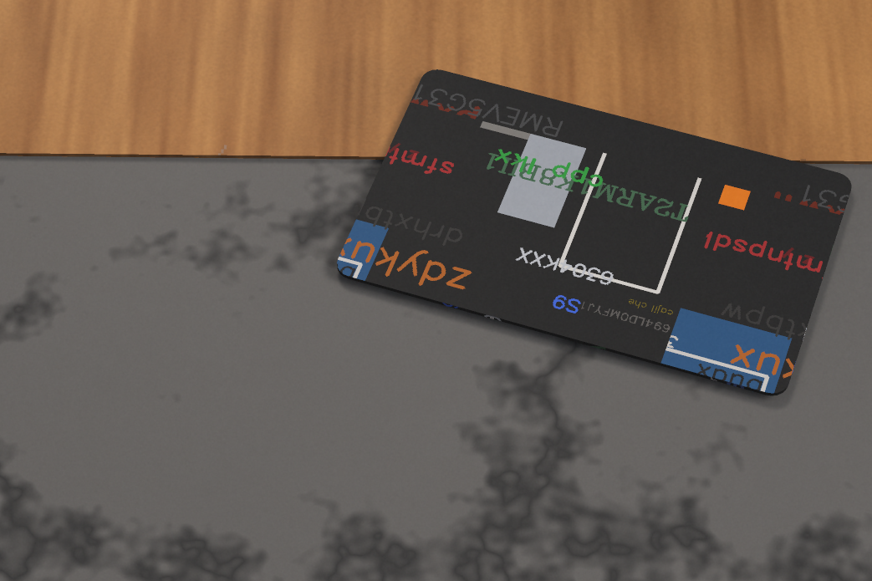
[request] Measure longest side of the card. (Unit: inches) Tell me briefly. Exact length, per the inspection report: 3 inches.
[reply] 3 inches end to end.
